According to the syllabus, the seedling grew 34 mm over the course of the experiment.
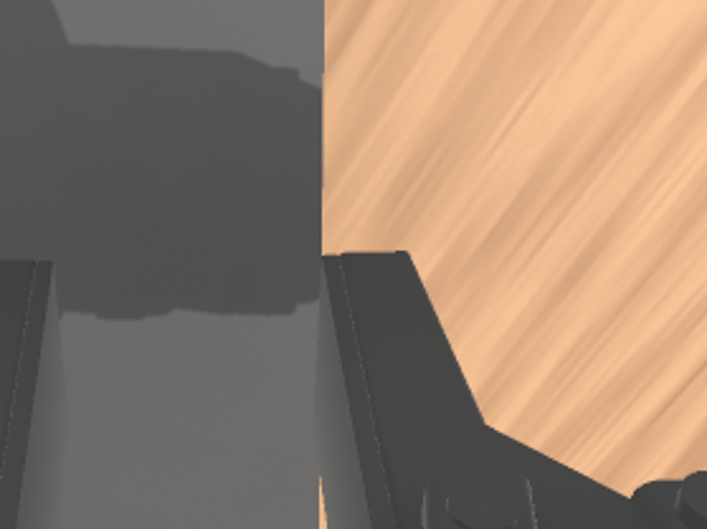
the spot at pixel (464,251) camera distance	205 mm
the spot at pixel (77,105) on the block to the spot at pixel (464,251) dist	105 mm
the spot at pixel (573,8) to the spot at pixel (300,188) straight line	80 mm
